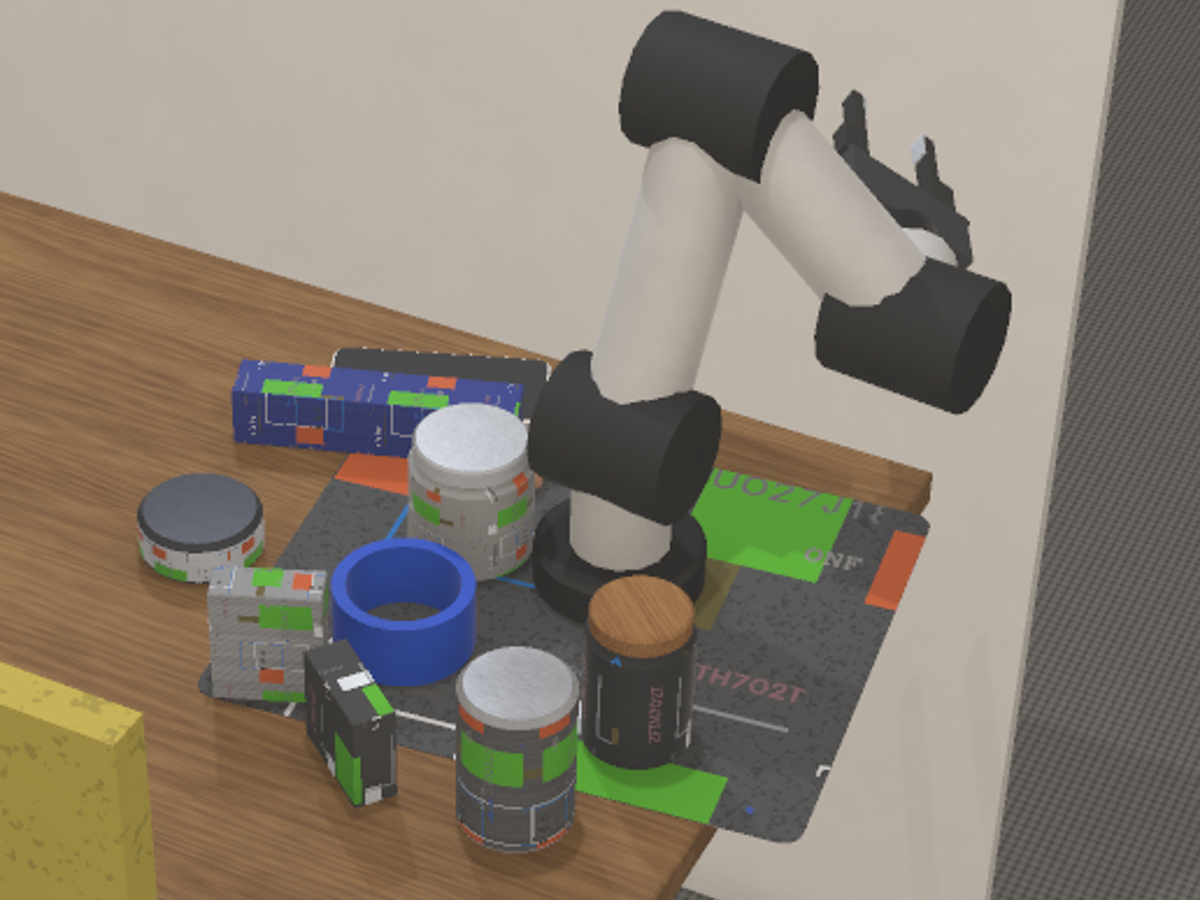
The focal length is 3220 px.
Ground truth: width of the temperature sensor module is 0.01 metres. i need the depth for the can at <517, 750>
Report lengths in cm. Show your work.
Physical span ≈ 12.6 cm
Opposite edges: (517, 647), (517, 852)
Span in the image = 852 − 647 = 205 px
Distance from the camera = focal length × physical span ÷ span in the image = 3220 × 12.6 ÷ 205 = 197.9 cm
